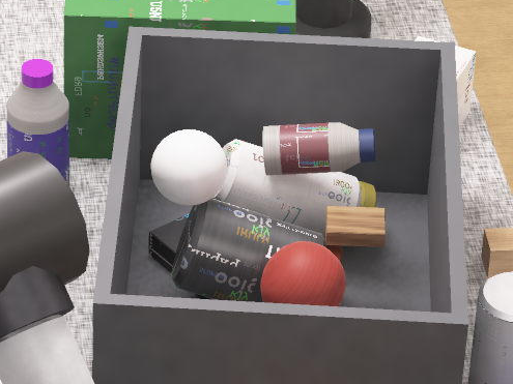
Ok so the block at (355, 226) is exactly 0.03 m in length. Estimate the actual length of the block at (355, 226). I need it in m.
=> It's 0.03 m long.
